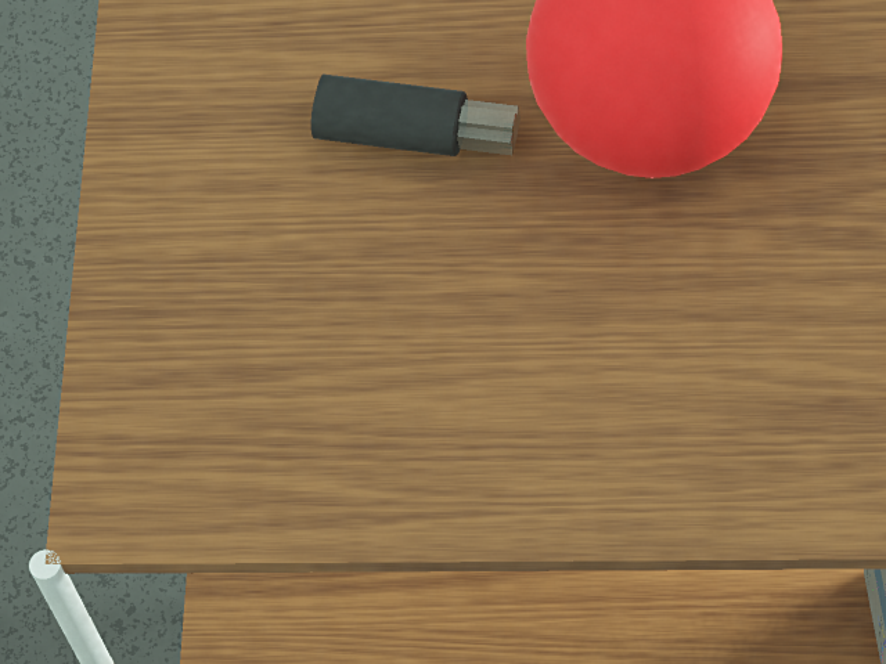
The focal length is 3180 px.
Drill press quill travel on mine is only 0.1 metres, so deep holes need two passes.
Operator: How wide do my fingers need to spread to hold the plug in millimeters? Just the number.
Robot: 17
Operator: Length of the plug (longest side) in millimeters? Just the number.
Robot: 55
